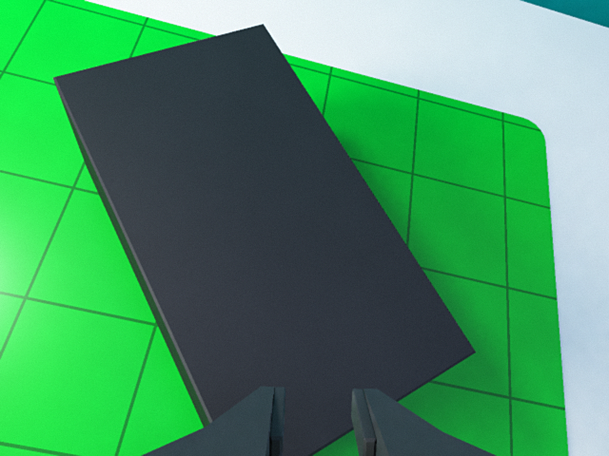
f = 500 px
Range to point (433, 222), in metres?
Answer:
0.257 metres
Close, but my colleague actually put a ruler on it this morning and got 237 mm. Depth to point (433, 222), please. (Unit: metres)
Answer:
0.237 metres
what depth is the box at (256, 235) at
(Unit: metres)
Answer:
0.154 metres
